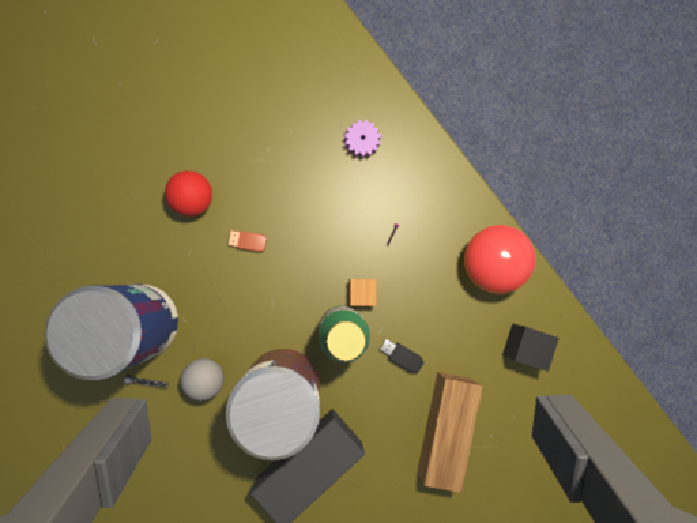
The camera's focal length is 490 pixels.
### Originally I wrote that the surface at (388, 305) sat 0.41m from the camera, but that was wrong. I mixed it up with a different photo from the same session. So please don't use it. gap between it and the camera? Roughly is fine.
~0.51m

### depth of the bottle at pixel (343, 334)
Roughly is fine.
~0.4m

